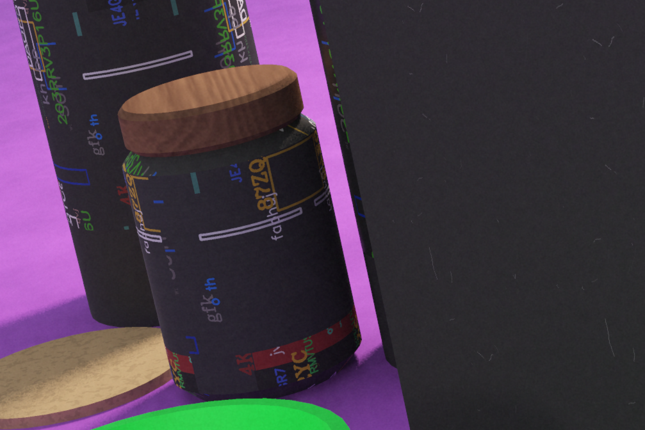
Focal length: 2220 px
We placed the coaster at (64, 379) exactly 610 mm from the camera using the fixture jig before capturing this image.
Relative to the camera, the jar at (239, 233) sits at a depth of 552 mm.
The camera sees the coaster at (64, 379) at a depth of 610 mm.
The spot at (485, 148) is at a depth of 358 mm.
